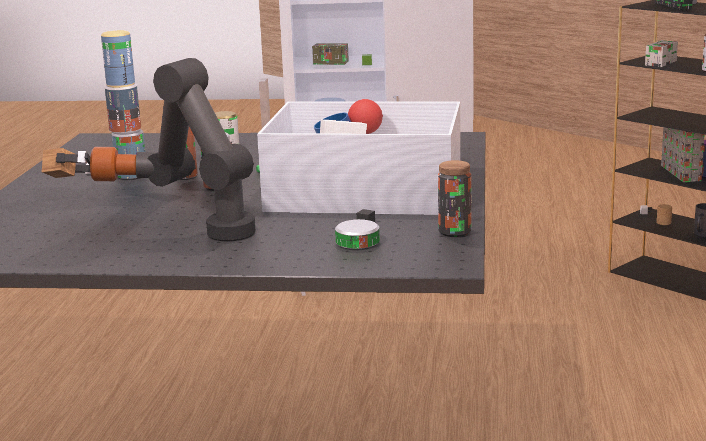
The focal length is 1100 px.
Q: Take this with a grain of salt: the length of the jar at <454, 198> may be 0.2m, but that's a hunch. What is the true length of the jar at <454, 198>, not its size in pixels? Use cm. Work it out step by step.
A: Depth ≈ 211.6 cm
Edges: (454, 160), (454, 236)
Size in pixels = 236 − 160 = 76 px
True size = depth × size in pixels / focal length = 211.6 × 76 / 1100 = 14.6 cm
